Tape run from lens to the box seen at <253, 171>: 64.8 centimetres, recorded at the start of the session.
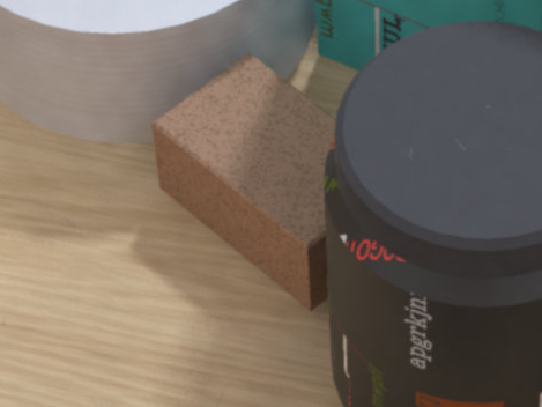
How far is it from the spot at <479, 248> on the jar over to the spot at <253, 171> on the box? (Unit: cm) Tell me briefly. Straight line: 11 centimetres.
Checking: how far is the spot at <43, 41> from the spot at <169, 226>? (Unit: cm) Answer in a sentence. I get 5.7 centimetres.
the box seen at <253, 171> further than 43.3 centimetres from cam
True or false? True
